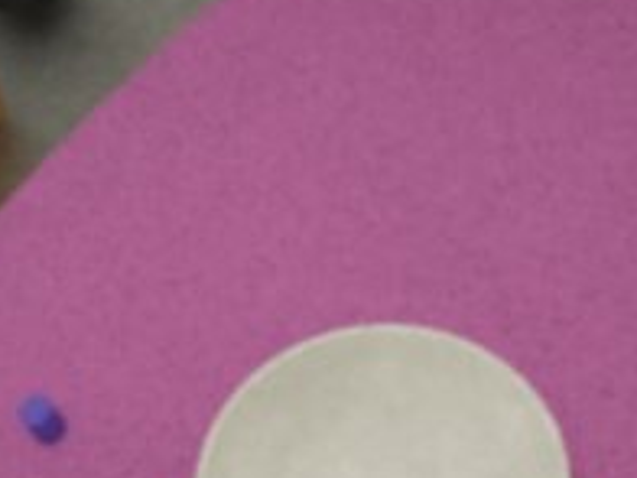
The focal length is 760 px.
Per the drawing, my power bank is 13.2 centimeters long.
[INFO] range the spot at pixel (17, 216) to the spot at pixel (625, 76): 52.4 centimeters
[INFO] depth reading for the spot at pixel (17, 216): 58.5 centimeters
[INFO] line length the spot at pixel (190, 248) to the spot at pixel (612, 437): 31 centimeters
